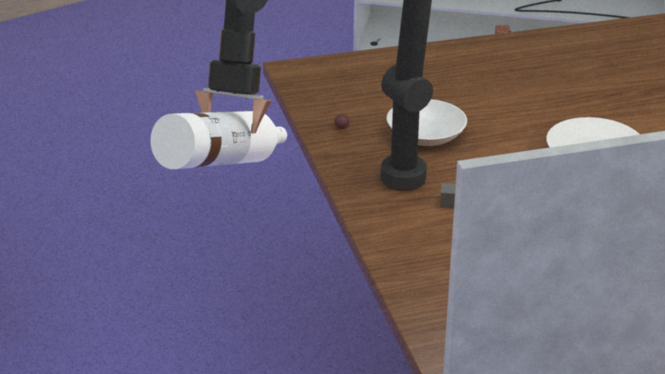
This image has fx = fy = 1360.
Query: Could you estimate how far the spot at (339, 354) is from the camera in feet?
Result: 10.2 feet
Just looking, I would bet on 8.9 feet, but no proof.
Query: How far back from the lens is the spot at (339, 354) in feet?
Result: 10.2 feet
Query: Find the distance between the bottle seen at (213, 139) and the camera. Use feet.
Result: 7.1 feet
